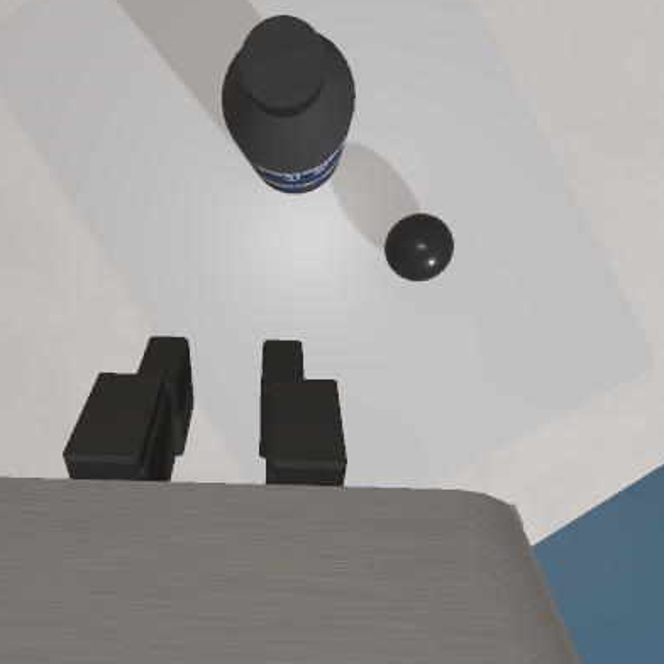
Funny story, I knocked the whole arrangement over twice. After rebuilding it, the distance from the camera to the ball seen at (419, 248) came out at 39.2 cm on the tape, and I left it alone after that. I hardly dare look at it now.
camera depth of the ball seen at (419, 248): 39.2 cm.
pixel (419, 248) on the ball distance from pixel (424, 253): 0.5 cm.
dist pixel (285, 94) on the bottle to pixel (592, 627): 217.2 cm.
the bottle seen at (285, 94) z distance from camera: 24.1 cm.
